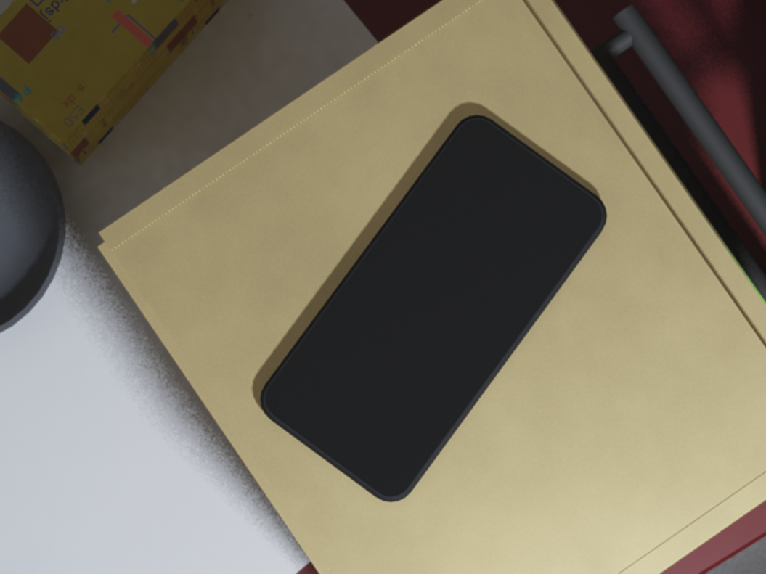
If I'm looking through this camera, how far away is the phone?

roughly 1.22 m

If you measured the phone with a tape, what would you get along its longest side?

roughly 0.15 m

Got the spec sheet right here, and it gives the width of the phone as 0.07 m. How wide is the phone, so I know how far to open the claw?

0.07 m

